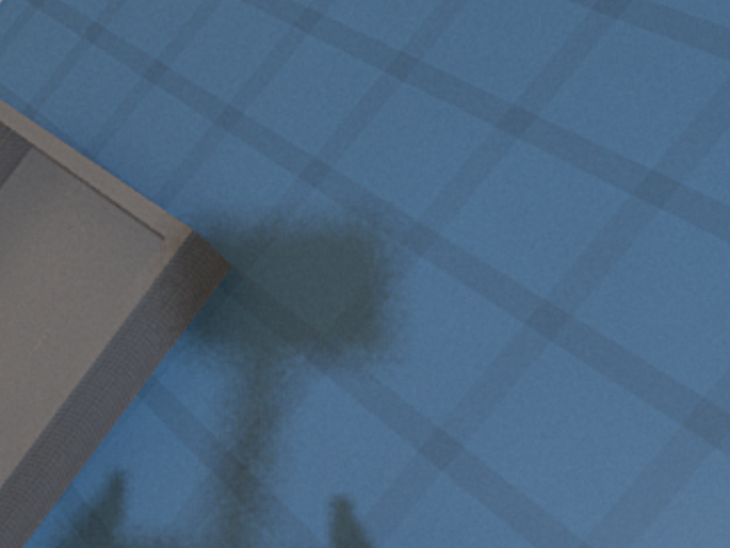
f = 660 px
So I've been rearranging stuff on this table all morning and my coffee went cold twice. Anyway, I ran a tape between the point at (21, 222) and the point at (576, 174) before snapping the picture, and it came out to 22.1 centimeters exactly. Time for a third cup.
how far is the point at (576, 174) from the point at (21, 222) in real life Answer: 22.1 centimeters
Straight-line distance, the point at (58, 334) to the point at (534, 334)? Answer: 17.7 centimeters
